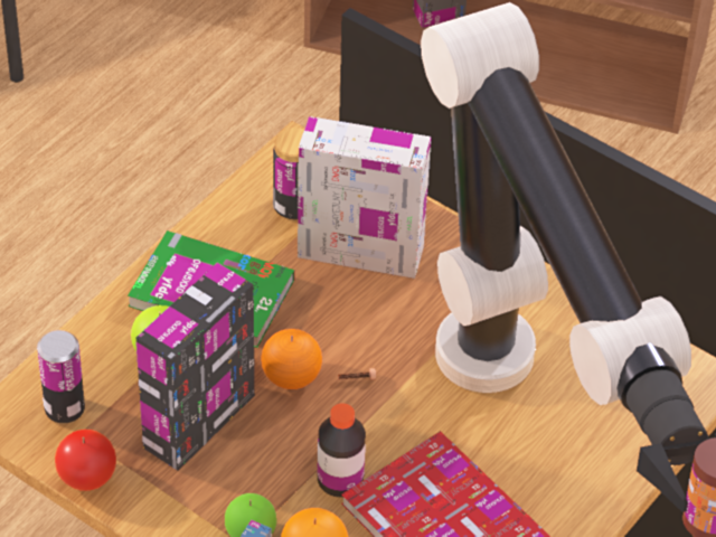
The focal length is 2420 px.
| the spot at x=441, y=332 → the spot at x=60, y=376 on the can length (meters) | 0.51 |
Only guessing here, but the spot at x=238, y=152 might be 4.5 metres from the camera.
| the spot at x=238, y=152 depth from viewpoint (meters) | 4.63 |
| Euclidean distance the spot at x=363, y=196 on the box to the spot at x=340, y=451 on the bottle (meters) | 0.39 |
